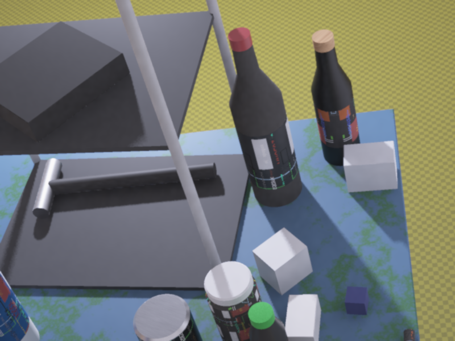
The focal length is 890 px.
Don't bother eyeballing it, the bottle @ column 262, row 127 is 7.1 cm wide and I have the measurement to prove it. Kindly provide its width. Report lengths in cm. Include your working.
Actual size = 7.1 cm (from the question)
There's nothing to calculate: the width is 7.1 cm.
